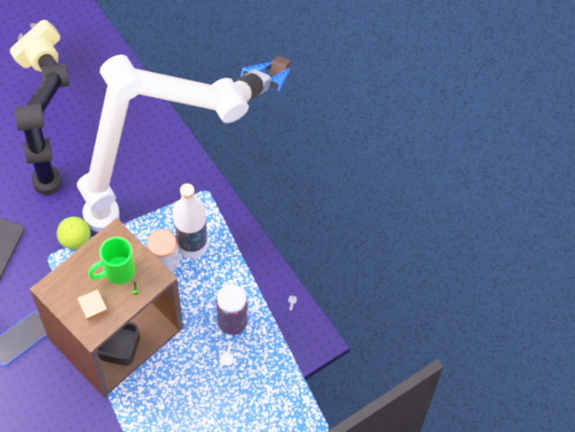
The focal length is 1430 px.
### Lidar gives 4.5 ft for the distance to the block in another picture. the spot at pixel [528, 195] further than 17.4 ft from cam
No.

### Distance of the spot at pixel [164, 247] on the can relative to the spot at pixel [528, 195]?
About 5.4 ft.

